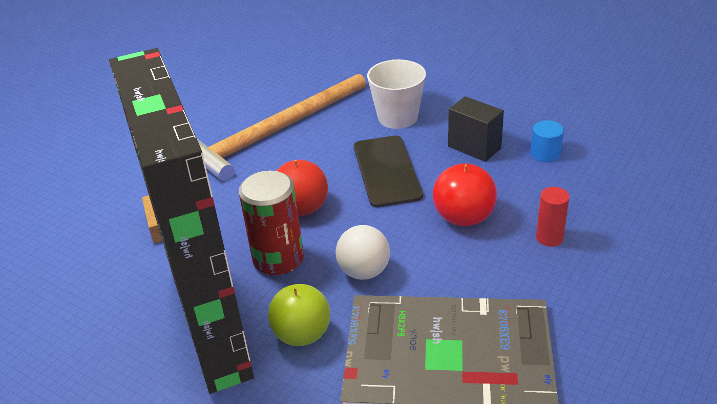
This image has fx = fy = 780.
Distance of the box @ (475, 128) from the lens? 1120 millimetres
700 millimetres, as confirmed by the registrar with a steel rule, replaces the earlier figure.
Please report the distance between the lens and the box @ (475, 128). 700 millimetres
